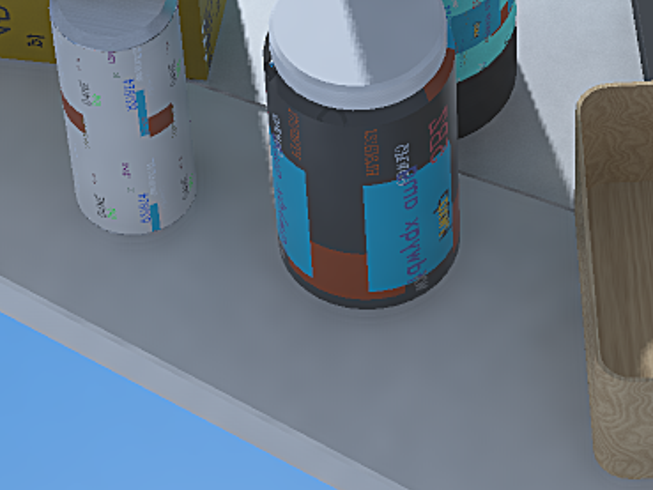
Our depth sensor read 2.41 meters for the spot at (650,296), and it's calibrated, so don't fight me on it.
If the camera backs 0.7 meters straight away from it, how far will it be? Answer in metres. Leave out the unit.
3.11

